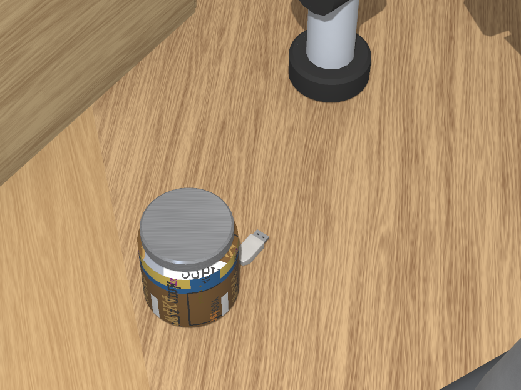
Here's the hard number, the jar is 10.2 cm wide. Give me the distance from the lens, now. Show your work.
Real span = 10.2 cm (as stated)
Opposite edges: (139, 258), (238, 256)
Apparent span = √((238 − 139)² + (258 − 256)²) = 99 px
Focal length ≈ 1170 px
Depth = focal length × real span / apparent span = 1170 × 10.2 / 99 = 120.5 cm
